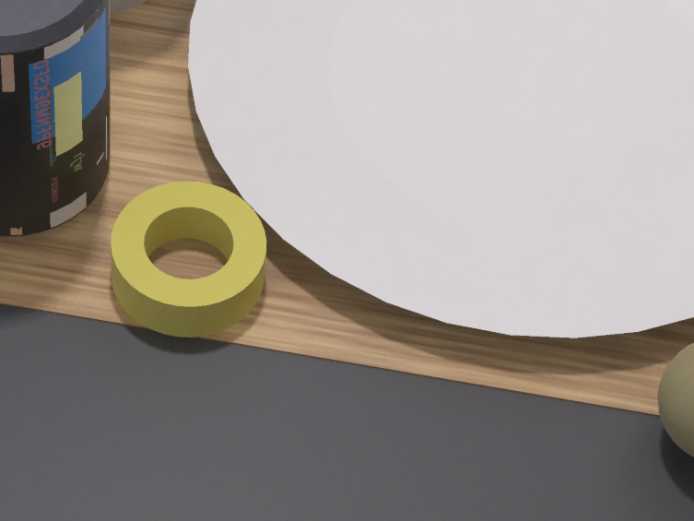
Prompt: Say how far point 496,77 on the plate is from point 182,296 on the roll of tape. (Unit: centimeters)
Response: About 16.8 cm.

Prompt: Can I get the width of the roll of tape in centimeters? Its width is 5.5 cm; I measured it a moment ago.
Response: 5.5 cm.

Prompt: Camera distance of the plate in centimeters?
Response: About 93.3 cm.

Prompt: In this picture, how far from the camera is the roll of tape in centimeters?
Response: About 85 cm.

